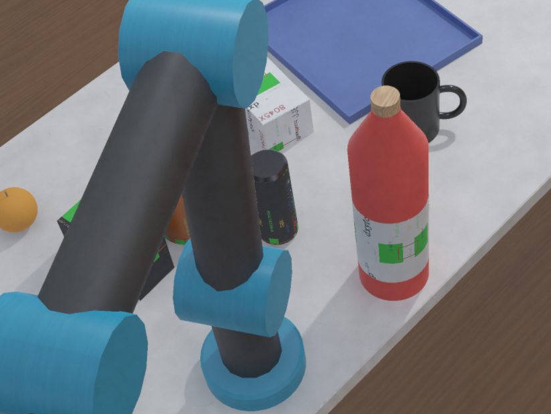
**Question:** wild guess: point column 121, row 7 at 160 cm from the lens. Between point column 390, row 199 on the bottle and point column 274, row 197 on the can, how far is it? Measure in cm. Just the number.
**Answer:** 20

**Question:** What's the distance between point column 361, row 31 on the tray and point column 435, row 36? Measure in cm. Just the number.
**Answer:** 11

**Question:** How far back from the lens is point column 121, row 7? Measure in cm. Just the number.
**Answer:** 312

